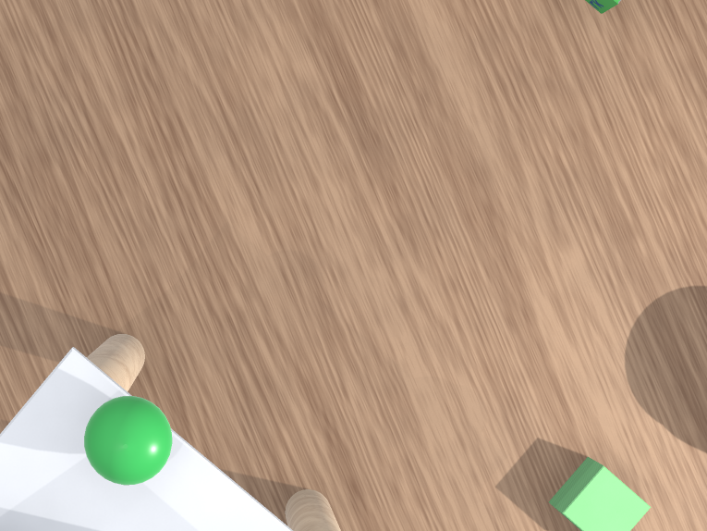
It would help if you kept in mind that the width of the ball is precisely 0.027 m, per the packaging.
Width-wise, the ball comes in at 0.027 m.
